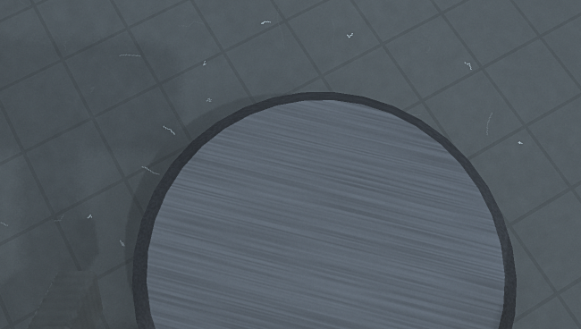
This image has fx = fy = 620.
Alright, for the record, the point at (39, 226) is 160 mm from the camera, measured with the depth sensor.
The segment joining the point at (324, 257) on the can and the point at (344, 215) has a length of 10 mm.
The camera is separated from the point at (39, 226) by 160 mm.
